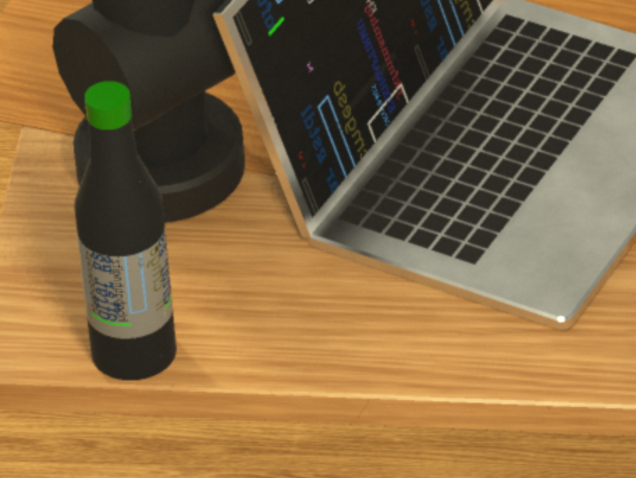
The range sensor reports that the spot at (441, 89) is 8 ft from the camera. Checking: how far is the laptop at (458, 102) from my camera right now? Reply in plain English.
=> Along the camera's viewing axis, the laptop at (458, 102) is 8 ft out.
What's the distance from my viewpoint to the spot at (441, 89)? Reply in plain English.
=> The spot at (441, 89) sits 8 ft from the camera.
